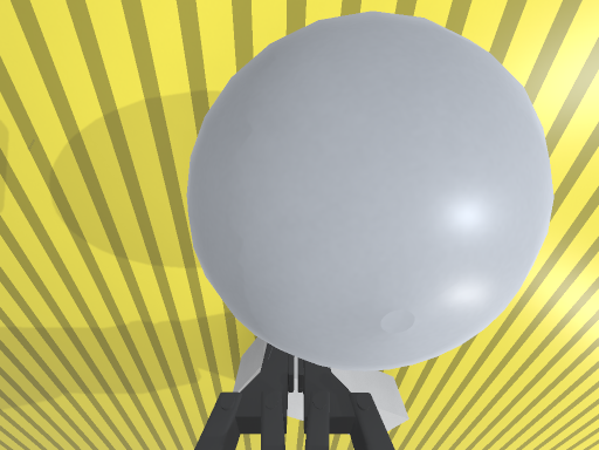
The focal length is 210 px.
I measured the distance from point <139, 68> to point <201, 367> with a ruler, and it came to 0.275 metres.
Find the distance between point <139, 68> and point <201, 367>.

0.275 metres

